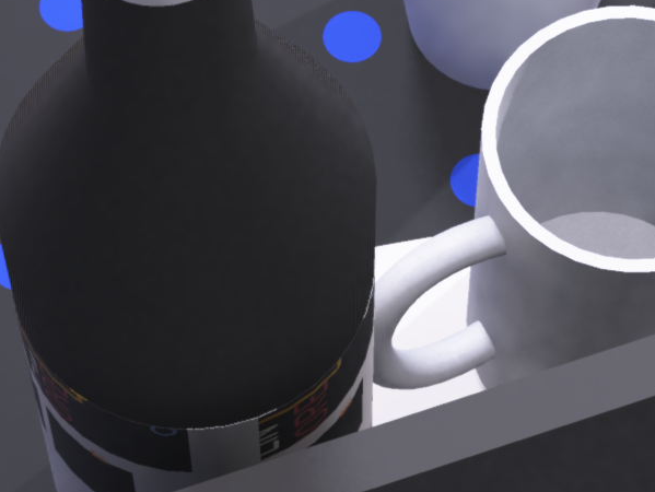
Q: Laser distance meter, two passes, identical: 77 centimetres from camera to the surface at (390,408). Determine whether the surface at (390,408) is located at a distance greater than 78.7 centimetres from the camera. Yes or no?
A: No.
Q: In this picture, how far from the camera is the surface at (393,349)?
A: 72.3 centimetres.
